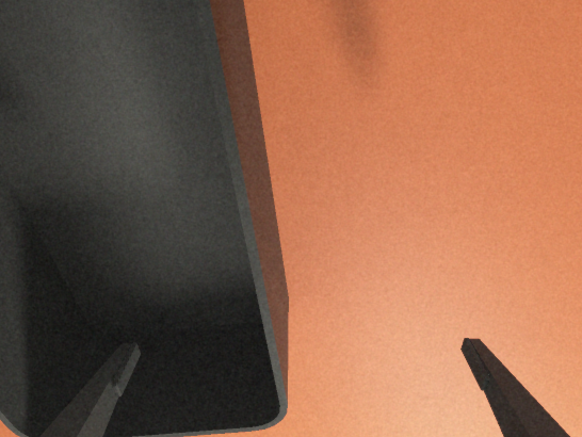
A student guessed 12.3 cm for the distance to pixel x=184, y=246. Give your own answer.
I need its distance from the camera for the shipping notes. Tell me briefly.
Measured from the camera, pixel x=184, y=246 is 15.5 cm away.
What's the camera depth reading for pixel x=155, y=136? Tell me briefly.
The distance between the lens and pixel x=155, y=136 is 13.1 cm.
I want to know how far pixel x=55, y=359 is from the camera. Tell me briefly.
Pixel x=55, y=359 is at a depth of 15.4 cm.
